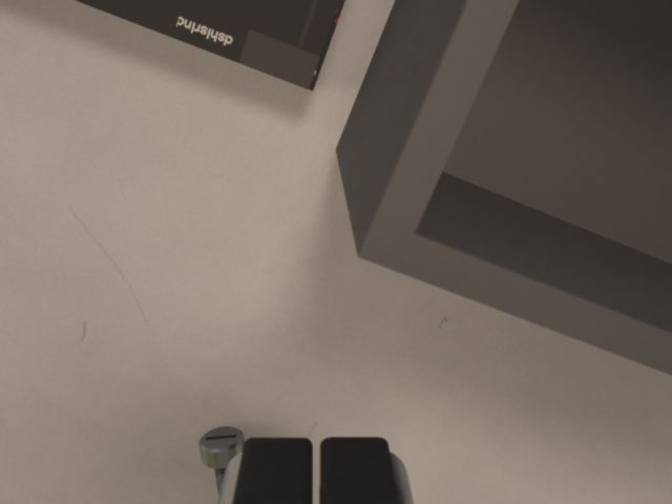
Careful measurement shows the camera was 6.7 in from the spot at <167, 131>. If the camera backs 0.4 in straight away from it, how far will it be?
7.1 in

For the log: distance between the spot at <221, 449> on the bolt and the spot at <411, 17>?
~5 in

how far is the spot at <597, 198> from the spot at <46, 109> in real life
~5.7 in

